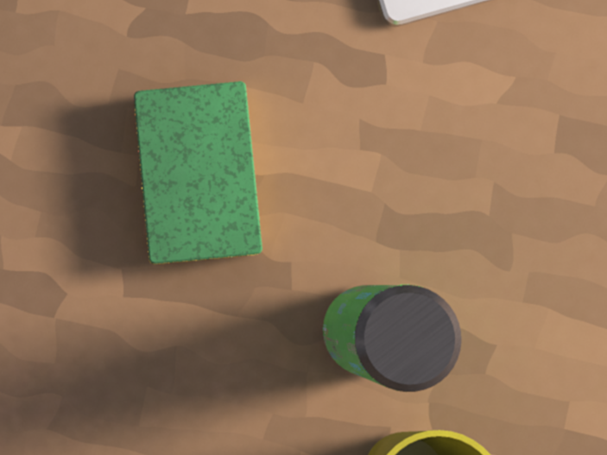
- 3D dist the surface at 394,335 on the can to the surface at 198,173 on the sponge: 167 mm
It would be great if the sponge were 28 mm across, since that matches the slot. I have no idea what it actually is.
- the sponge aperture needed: 65 mm
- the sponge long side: 100 mm
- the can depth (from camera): 696 mm
